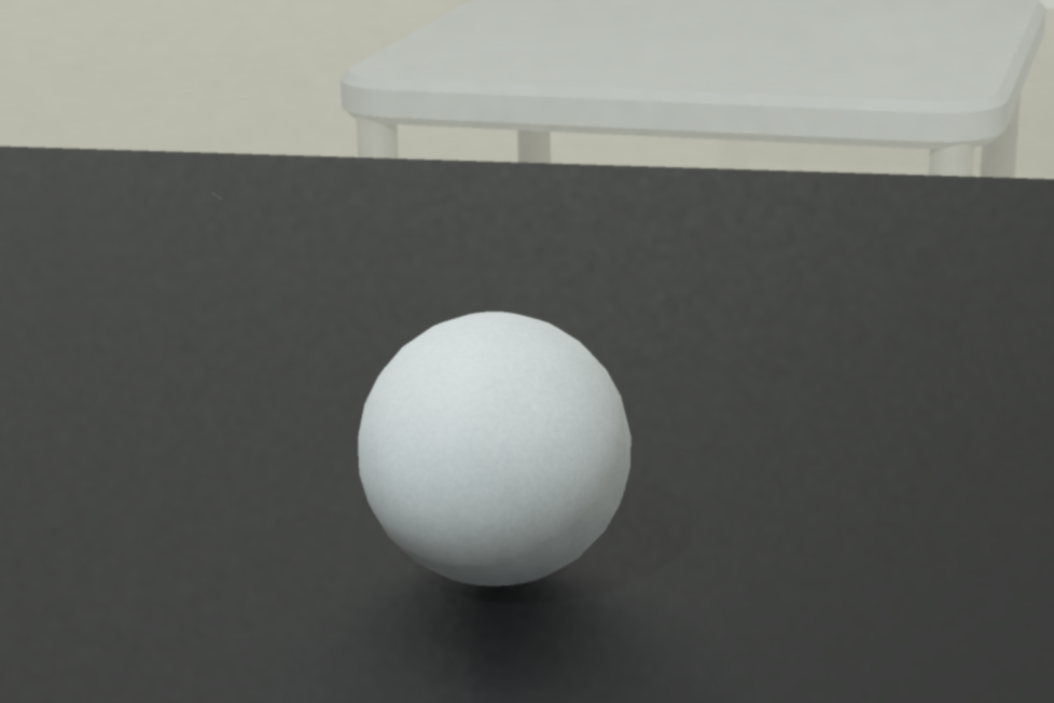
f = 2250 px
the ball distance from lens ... 332 mm
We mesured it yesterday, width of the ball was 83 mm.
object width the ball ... 83 mm
